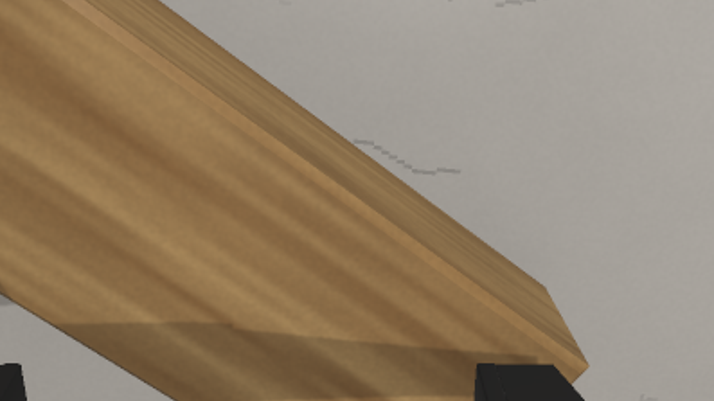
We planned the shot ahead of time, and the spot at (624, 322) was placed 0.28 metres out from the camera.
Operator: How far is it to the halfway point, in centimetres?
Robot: 14 cm
